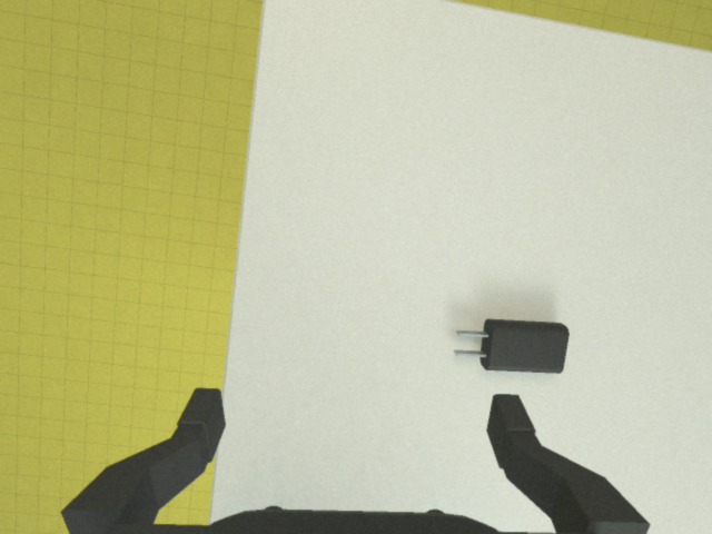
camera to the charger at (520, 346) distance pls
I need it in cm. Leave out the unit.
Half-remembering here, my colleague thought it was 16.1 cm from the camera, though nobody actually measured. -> 25.8
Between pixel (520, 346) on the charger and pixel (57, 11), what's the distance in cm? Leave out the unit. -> 126.7
